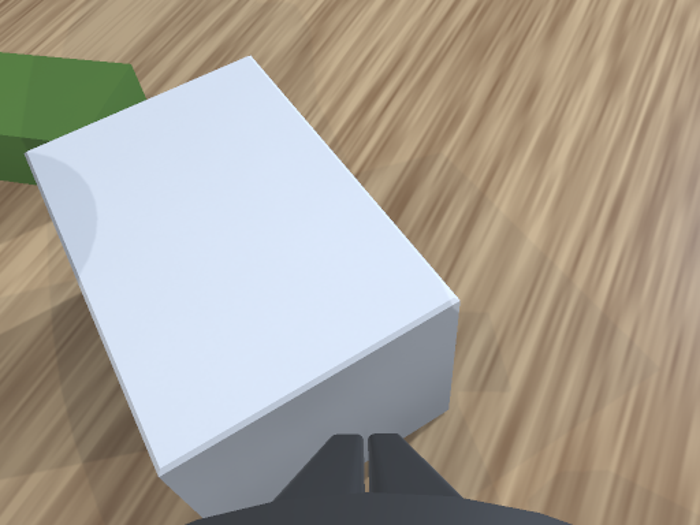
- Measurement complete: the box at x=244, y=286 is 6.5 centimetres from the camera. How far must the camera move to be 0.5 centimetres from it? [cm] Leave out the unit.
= 6
